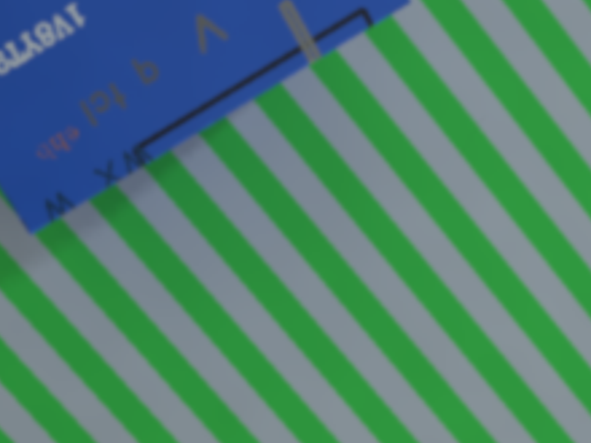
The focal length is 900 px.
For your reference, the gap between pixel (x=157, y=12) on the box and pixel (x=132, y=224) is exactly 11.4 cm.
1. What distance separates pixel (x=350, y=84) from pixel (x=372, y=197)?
4.5 cm
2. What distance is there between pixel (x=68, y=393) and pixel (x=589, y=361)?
21.4 cm
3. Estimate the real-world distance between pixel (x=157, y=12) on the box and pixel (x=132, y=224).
11.4 cm
